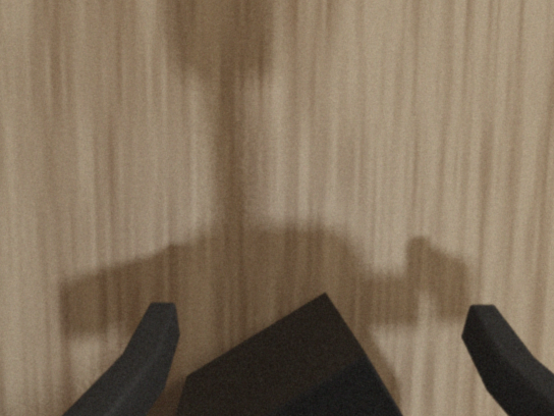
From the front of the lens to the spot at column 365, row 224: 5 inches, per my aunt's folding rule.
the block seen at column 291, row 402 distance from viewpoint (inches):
3
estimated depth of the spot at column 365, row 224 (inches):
5
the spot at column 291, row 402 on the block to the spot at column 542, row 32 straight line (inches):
5
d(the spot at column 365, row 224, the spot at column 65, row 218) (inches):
3
